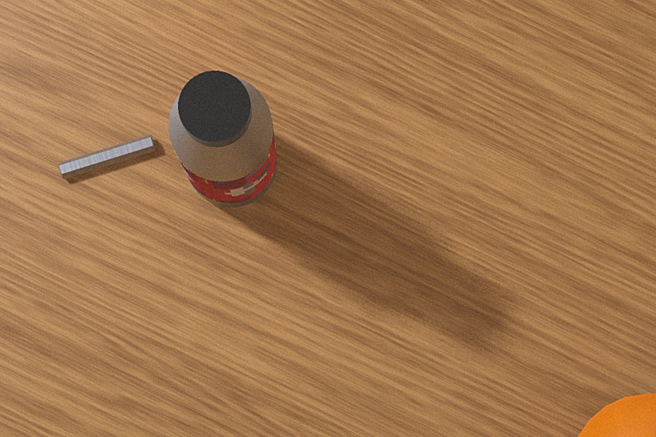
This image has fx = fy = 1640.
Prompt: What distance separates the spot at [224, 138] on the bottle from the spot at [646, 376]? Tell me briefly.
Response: The distance is about 0.26 metres.

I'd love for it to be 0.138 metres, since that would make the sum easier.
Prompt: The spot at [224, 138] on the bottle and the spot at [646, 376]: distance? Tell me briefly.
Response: It comes to 0.26 metres.

